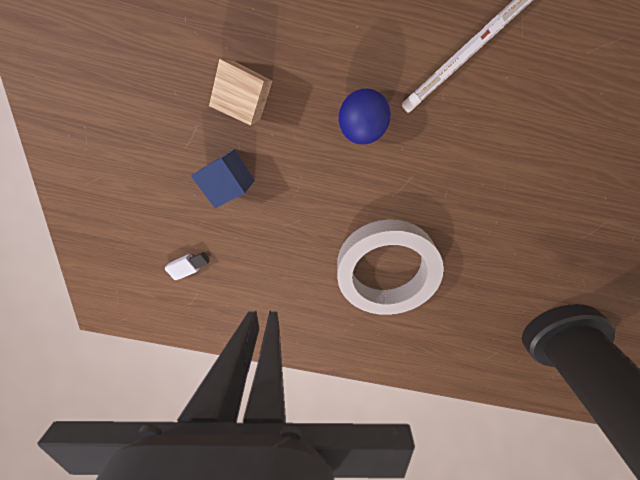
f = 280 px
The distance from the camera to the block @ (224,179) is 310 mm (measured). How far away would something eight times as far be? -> 2480 mm
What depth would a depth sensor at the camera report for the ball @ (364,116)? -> 264 mm
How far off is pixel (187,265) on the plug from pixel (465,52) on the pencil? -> 424 mm
